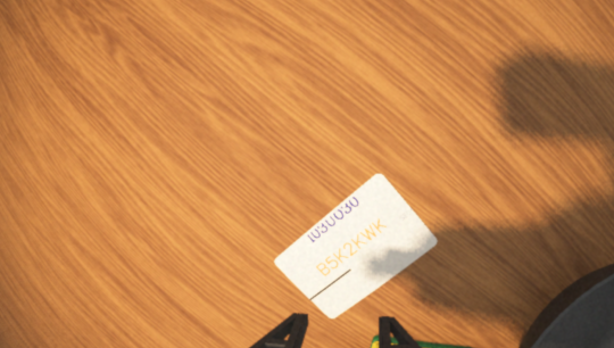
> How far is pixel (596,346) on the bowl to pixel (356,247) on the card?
21.1 centimetres
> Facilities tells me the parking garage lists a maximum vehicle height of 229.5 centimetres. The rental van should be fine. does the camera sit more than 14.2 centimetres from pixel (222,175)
Yes
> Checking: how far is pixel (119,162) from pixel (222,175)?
8.9 centimetres
